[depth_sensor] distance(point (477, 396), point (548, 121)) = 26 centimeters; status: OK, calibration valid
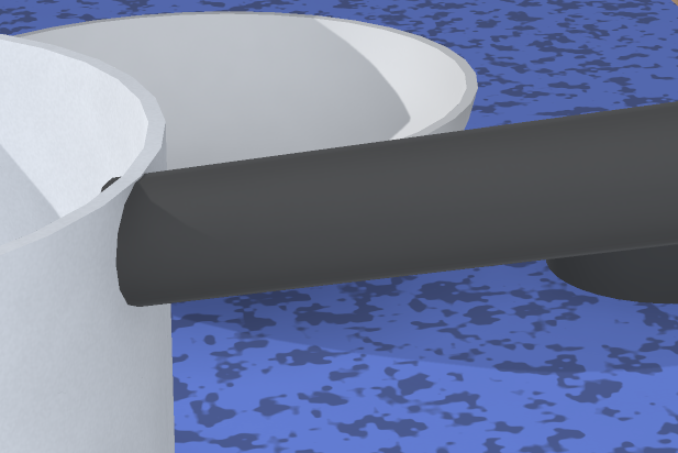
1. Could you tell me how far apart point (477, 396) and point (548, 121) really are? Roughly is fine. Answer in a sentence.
You said it's 26 centimeters.
